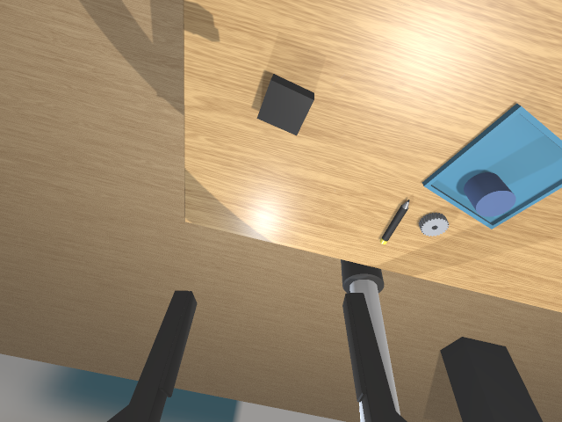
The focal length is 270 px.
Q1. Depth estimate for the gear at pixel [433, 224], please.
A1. 476 mm.

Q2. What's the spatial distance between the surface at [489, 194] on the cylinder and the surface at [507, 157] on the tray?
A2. Around 64 mm, point to point.

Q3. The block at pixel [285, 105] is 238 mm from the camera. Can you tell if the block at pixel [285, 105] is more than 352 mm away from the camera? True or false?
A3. False.

